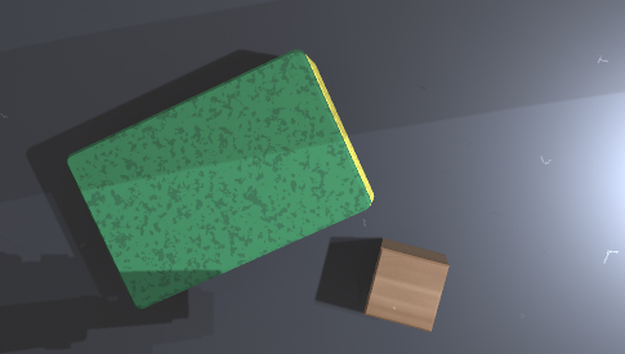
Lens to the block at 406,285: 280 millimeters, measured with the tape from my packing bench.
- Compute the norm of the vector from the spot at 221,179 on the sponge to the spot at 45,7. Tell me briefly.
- I get 135 millimeters.
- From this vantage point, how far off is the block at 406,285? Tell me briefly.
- Using the given value, 280 millimeters.
